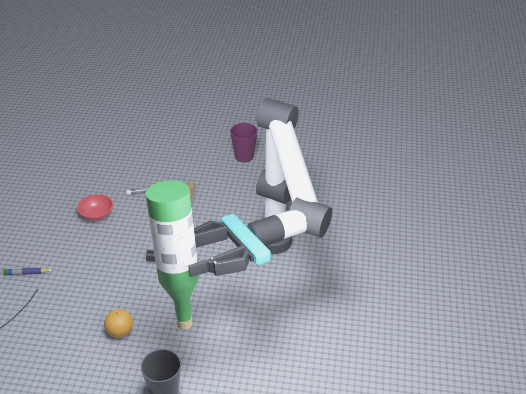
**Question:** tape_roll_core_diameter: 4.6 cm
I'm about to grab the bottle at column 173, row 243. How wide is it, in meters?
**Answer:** 0.07

